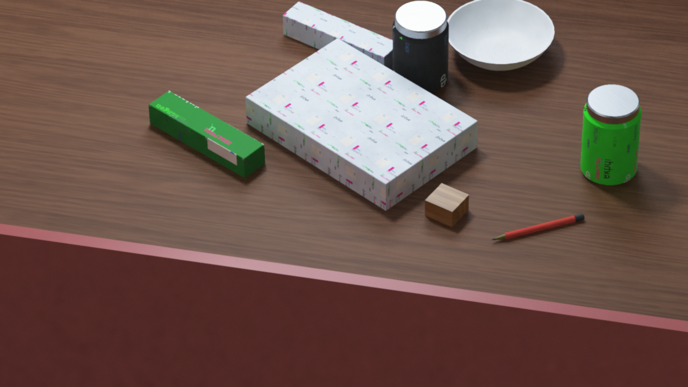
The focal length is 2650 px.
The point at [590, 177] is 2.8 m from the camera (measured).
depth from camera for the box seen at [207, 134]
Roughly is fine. 2.8 m
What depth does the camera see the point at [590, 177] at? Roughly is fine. 2.8 m
